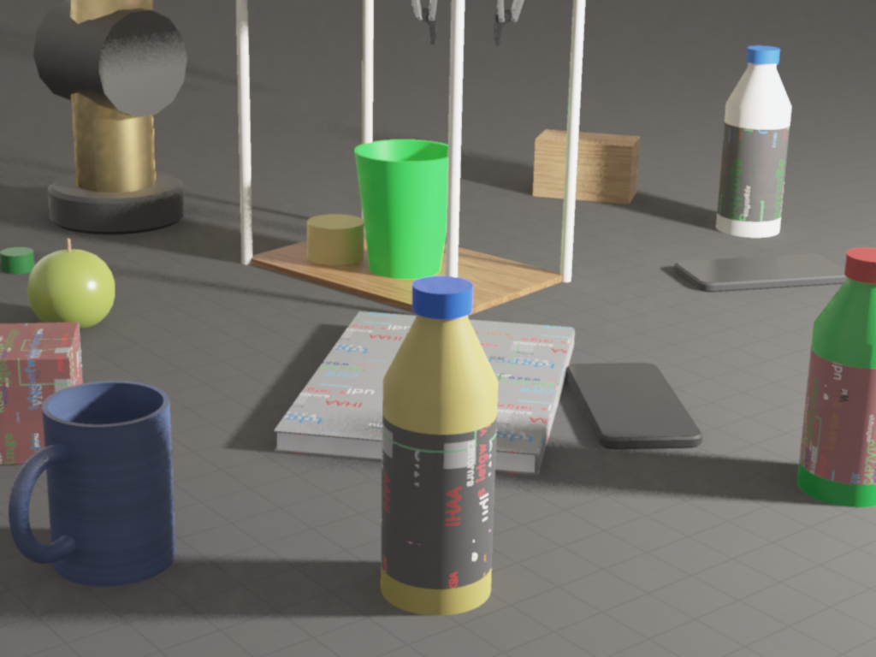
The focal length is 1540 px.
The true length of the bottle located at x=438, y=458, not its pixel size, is 173 mm.
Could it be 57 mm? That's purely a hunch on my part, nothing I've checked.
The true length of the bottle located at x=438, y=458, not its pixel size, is 173 mm.
